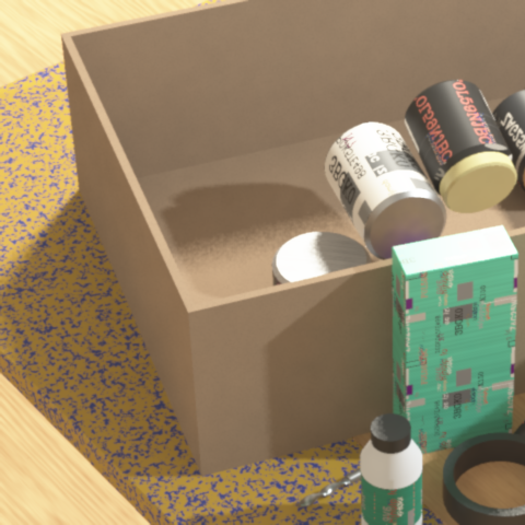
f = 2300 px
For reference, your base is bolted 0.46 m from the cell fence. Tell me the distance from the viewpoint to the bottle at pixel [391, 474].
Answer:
about 1.71 m
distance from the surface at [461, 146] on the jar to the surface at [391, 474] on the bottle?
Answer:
about 0.33 m
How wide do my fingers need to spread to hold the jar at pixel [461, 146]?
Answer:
about 0.07 m
